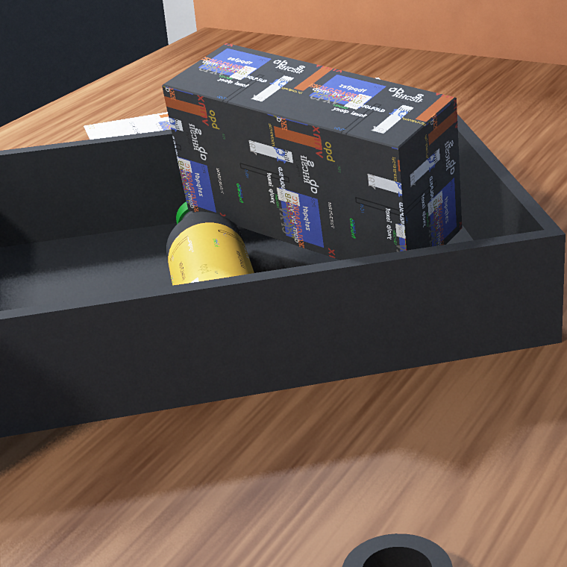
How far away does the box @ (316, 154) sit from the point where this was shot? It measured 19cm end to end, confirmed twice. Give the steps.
Physical span = 19.0 cm, as given
Edge pixels: (170, 124), (460, 193)
Span in pixels = √((460 - 170)² + (193 - 124)²) = 298 px
Focal length ≈ 1180 px
Depth = focal length × physical span / span in pixels = 1180 × 19.0 / 298 = 75.2 cm
